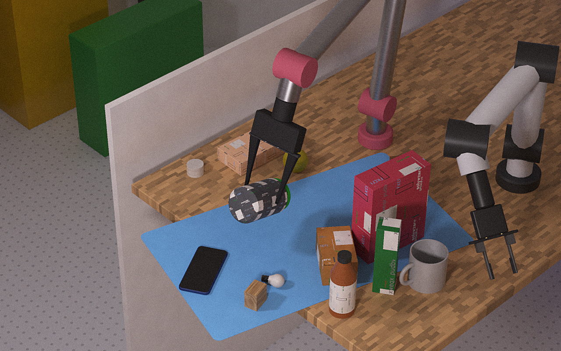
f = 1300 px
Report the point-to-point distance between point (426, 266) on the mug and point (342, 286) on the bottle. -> 0.7 feet
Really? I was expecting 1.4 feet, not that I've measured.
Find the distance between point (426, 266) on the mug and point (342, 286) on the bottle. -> 0.7 feet
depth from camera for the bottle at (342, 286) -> 9 feet
